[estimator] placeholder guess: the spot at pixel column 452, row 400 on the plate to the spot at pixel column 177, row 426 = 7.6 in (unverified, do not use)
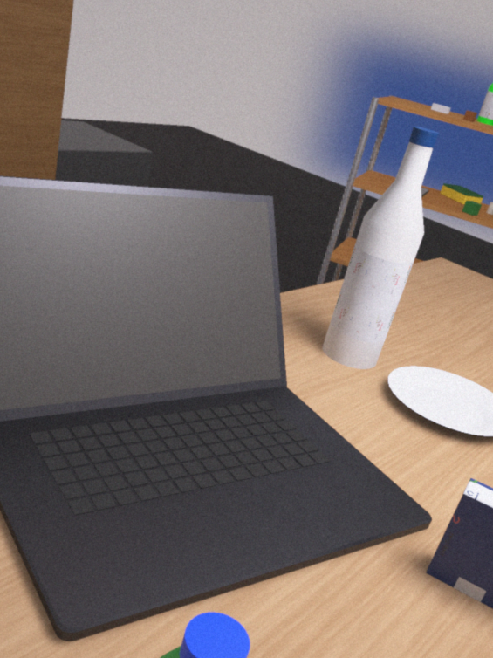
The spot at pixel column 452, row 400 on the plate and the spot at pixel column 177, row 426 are 15.5 in apart.
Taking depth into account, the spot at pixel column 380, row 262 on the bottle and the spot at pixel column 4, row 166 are 62.2 in apart.
